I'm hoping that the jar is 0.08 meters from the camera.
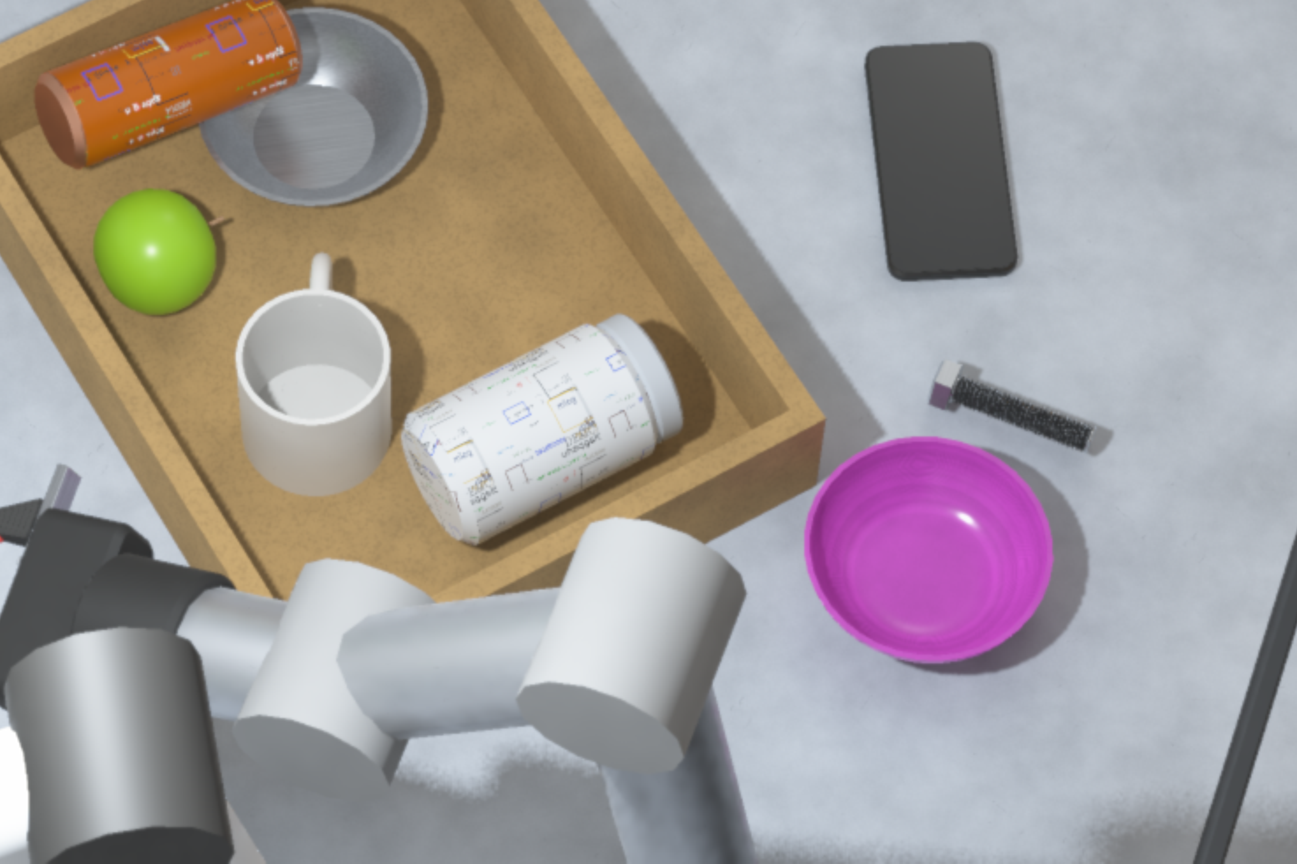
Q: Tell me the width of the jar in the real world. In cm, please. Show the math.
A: Distance: about 253.5 cm
Opposite edges: (510, 364), (575, 492)
Size in the image = sqrt((575 - 510)^2 + (492 - 364)^2) = 144 px
Focal length: about 5050 px
Actual size = distance * size in the image / focal length = 253.5 * 144 / 5050 = 7.2 cm
